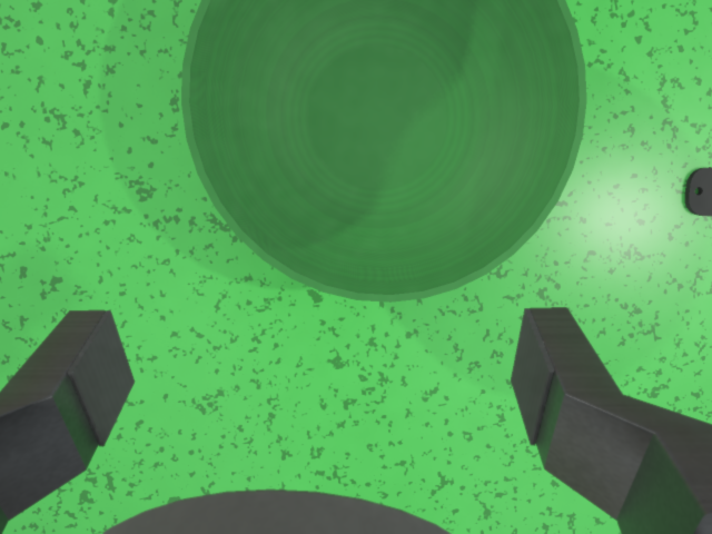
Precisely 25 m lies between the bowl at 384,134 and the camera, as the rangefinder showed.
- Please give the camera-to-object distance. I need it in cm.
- Roughly 25.1 cm. The 25 m figure must have the wrong number or unit.
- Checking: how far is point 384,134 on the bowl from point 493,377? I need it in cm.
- It comes to 13.1 cm.
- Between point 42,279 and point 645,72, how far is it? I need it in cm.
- roughly 29.9 cm
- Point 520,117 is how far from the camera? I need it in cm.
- 23.8 cm from the camera.
